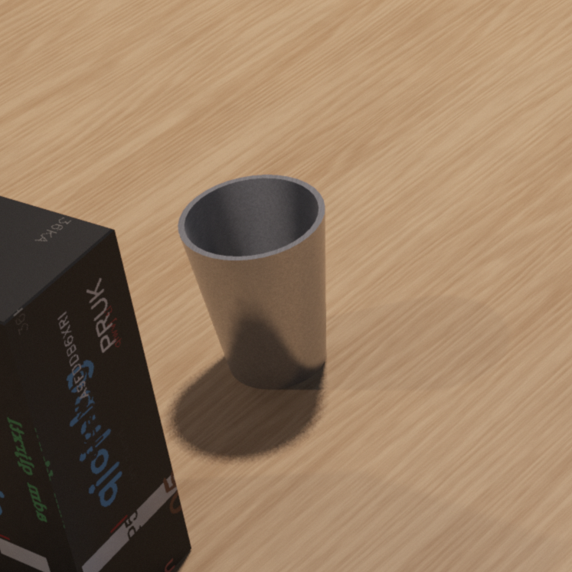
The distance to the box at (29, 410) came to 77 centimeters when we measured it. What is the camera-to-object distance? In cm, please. 77 centimeters
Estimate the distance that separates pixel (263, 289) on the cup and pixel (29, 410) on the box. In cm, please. ~20 centimeters
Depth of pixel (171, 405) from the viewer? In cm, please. ~100 centimeters
